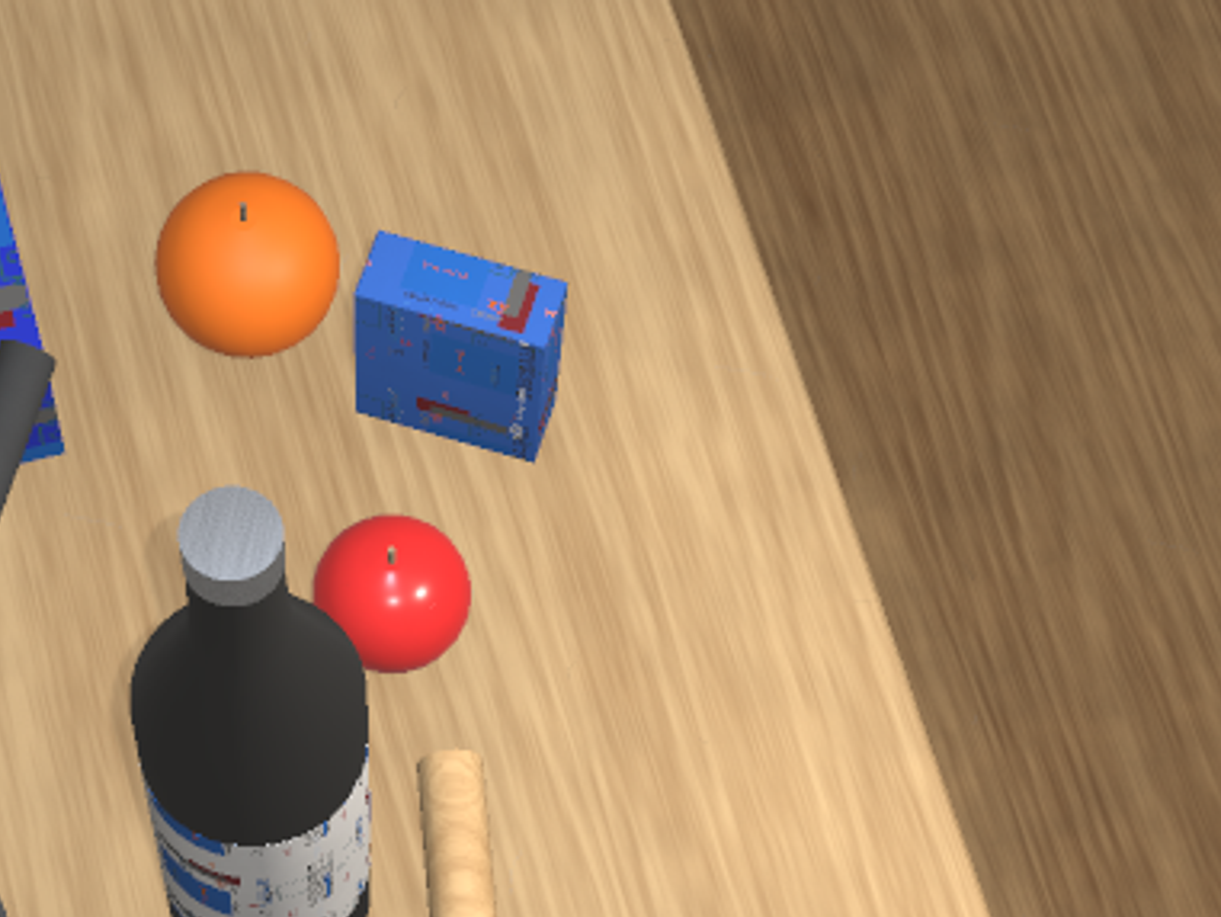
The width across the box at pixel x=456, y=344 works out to 7.8 cm.
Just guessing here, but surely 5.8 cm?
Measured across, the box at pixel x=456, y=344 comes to 7.8 cm.
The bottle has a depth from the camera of 93.6 cm.
